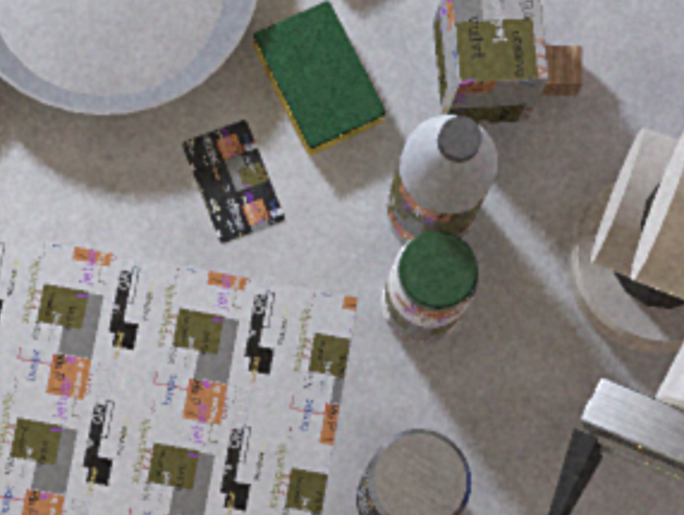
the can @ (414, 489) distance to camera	1.87 m
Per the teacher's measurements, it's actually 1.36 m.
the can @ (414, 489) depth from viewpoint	1.36 m
